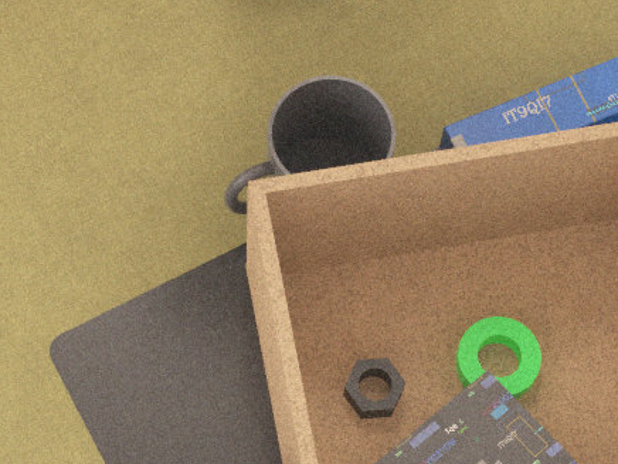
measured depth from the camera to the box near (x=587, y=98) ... 1.6 m
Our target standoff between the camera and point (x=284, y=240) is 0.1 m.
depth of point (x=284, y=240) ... 1.5 m
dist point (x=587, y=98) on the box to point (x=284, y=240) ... 0.3 m
